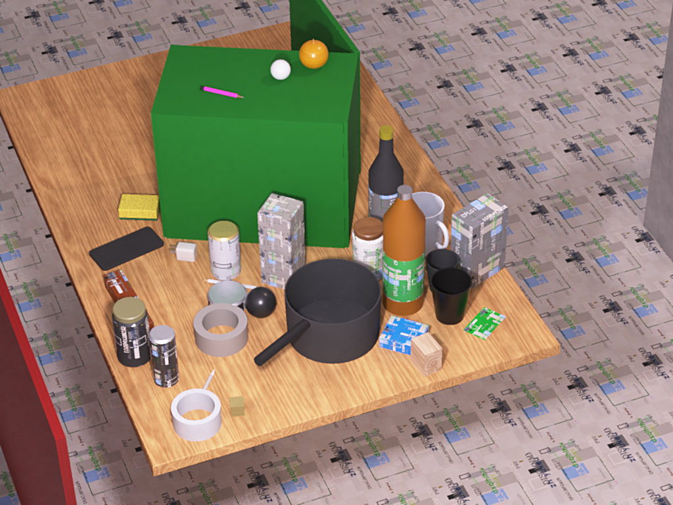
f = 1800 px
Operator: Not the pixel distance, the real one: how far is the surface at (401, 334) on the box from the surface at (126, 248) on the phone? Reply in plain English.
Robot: roughly 0.67 meters
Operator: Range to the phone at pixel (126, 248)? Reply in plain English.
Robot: The camera is 3.97 meters from the phone at pixel (126, 248).
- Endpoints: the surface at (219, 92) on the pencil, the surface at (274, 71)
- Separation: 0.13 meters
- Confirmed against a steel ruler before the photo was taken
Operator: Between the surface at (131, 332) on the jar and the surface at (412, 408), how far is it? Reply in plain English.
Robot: 1.47 meters
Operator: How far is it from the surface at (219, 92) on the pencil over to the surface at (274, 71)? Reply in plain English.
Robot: Based on your figure, 0.13 meters.
